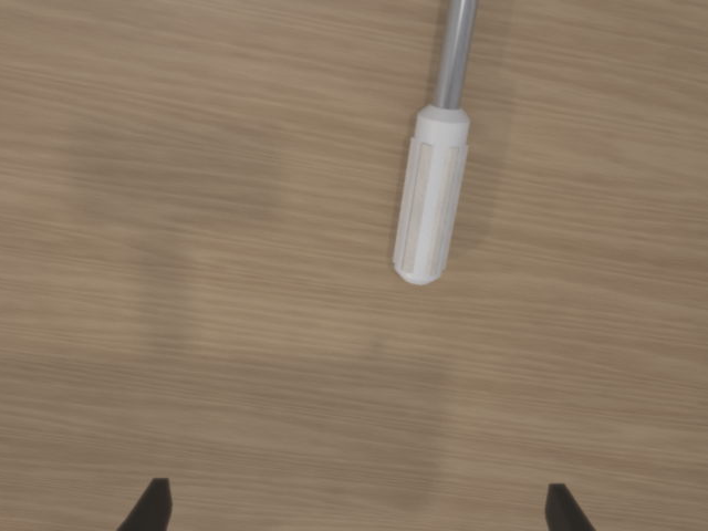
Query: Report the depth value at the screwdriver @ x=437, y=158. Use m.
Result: Roughly 0.192 m from the viewpoint.
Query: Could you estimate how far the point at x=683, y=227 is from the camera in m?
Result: Depth: 0.222 m.
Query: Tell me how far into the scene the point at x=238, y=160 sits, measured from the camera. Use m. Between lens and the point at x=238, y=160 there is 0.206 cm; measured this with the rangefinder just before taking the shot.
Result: I think there's been a mix-up: it looks like 0.206 m, not 0.206 cm.
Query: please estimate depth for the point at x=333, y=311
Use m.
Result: Depth: 0.231 m.
